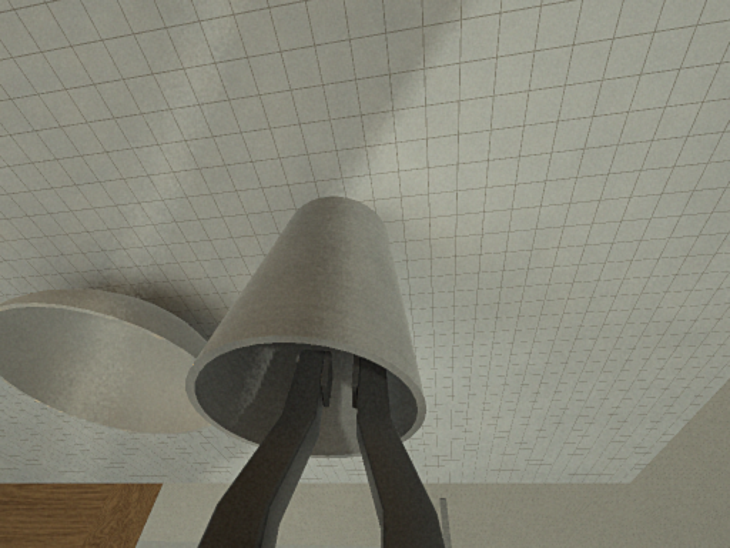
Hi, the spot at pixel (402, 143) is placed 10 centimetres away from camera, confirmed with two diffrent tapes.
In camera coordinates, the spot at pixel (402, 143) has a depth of 10 centimetres.
